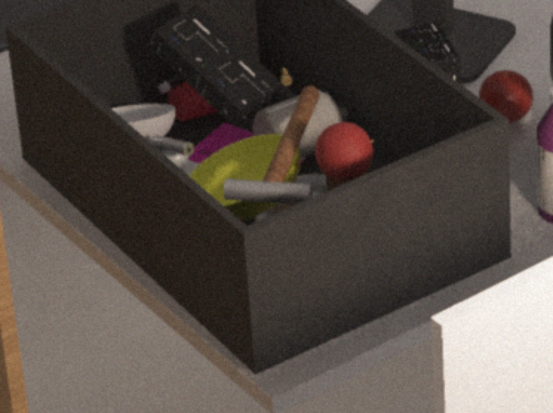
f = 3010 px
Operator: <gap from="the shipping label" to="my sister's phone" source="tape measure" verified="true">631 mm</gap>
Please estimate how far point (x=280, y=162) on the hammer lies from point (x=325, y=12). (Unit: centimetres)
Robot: around 33 cm
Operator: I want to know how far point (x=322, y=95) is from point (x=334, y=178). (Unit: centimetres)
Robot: around 27 cm
